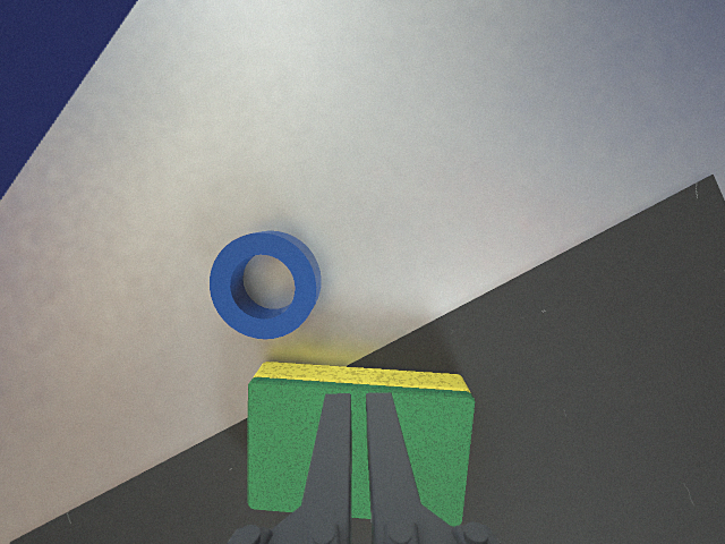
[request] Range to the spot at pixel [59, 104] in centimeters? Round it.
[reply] approximately 52cm
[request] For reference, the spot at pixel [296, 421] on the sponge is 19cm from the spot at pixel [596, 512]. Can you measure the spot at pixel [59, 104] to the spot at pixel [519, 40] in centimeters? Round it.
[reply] approximately 67cm
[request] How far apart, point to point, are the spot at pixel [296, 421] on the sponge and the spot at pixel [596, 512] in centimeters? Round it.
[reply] 19cm
